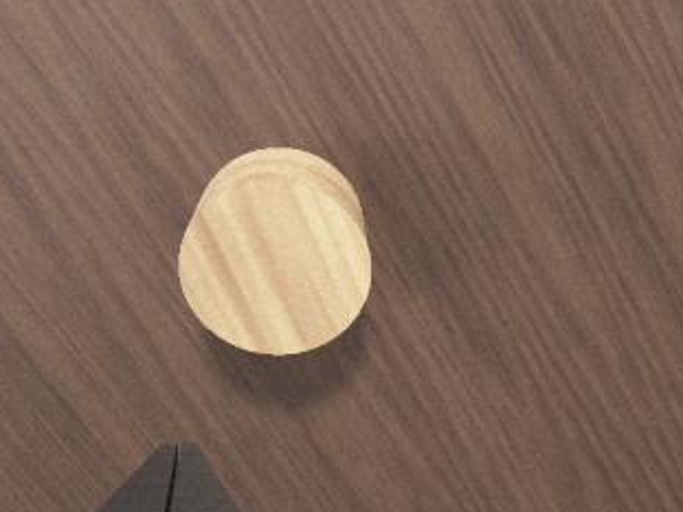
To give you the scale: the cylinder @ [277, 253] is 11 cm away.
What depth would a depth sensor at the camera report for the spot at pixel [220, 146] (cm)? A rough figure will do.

Depth: 12 cm.

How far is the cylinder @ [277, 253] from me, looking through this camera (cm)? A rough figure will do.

It's 11 cm, as stated.

